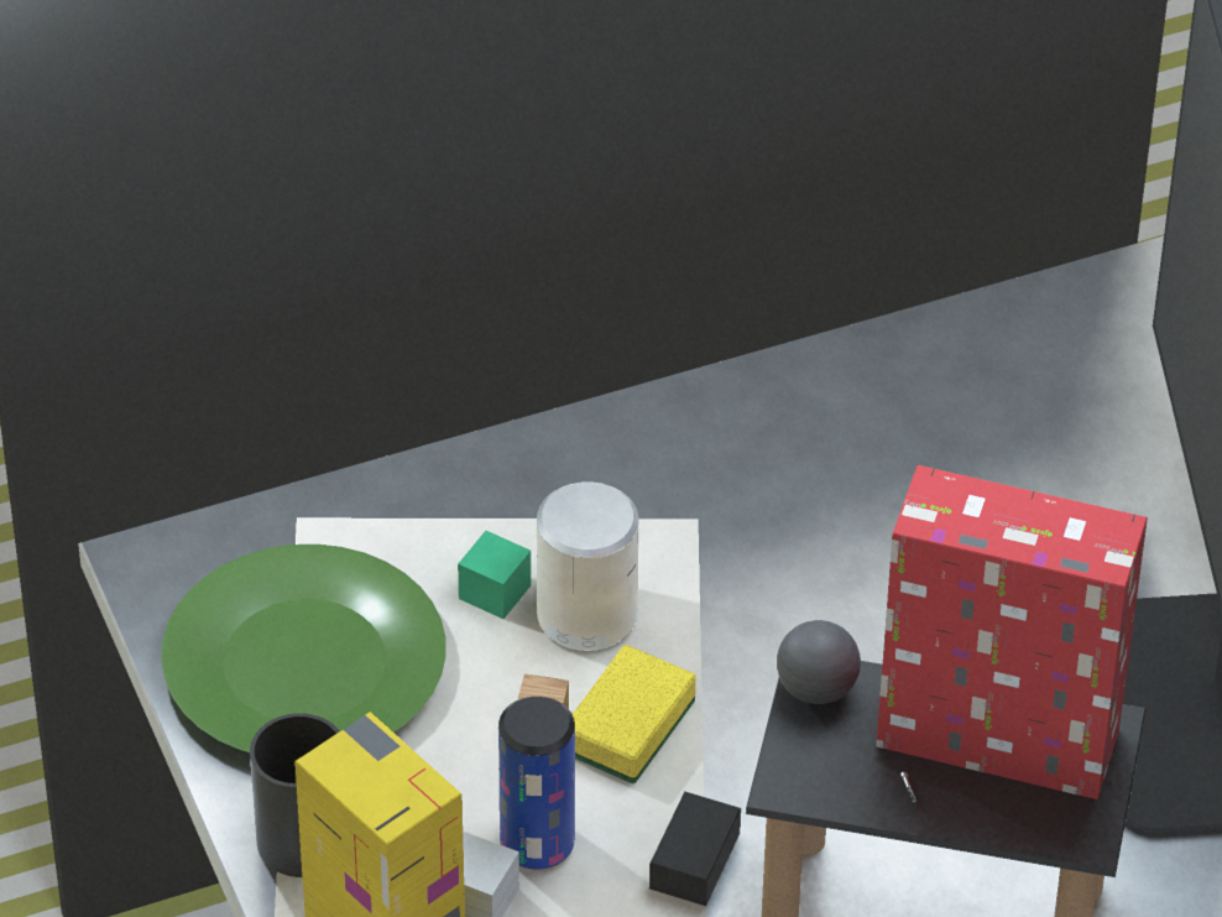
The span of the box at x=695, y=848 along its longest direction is 0.08 m.
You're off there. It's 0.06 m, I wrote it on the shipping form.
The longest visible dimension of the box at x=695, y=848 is 0.06 m.
